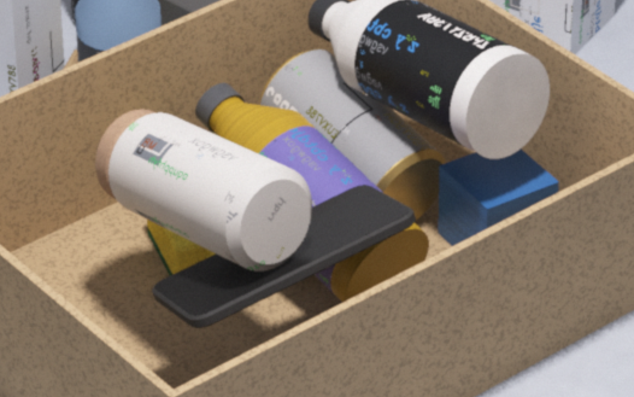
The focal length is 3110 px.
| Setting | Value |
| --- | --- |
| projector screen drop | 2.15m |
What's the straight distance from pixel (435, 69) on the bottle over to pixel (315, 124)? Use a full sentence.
The distance from pixel (435, 69) on the bottle to pixel (315, 124) is 0.12m.

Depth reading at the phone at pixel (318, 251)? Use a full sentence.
The range from the camera to the phone at pixel (318, 251) is 1.83m.

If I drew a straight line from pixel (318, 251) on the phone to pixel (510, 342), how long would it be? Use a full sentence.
The segment joining pixel (318, 251) on the phone and pixel (510, 342) has a length of 0.14m.

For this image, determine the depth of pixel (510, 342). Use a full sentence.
The depth of pixel (510, 342) is 1.89m.

